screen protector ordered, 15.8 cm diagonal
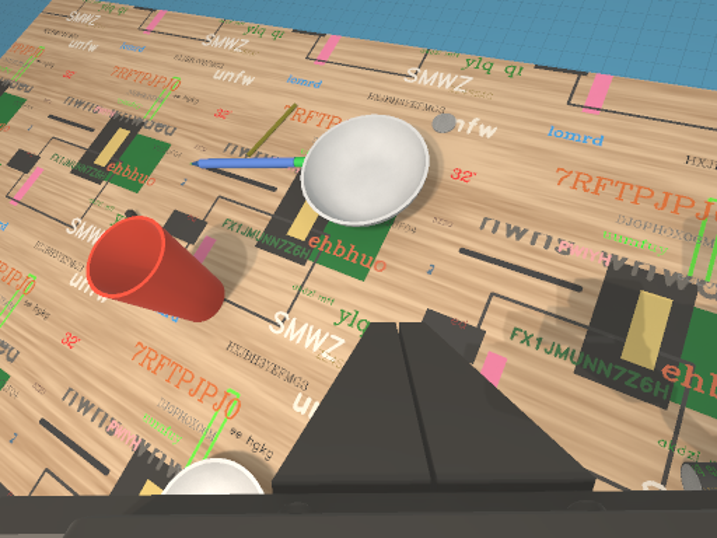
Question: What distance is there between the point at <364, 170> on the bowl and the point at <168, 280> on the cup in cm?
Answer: 20.6 cm

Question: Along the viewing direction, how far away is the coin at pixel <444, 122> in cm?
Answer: 41.2 cm

